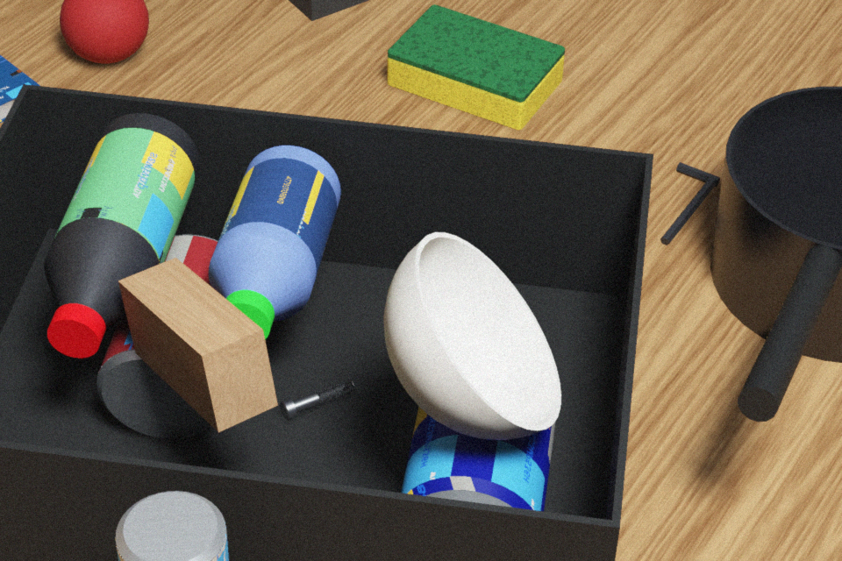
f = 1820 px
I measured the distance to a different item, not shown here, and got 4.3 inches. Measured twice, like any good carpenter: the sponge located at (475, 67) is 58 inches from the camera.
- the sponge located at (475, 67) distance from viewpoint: 58 inches.
